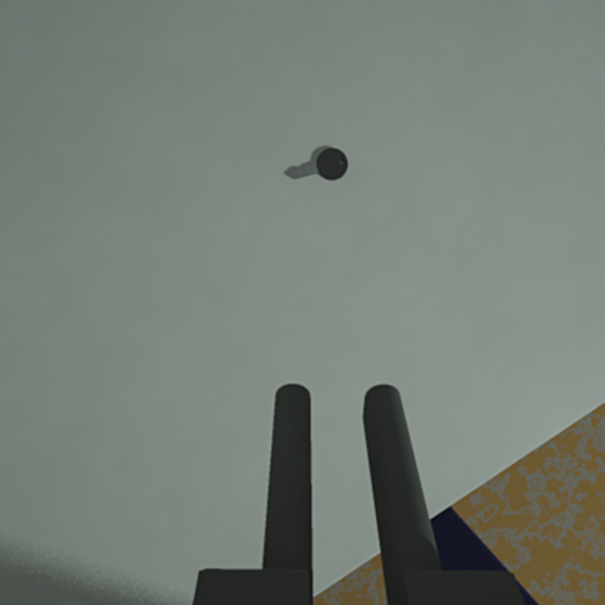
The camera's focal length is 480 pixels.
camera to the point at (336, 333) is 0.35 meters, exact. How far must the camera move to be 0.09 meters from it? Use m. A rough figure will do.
0.26
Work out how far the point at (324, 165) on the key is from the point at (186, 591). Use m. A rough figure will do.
0.32
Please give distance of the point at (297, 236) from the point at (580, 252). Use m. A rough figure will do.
0.21
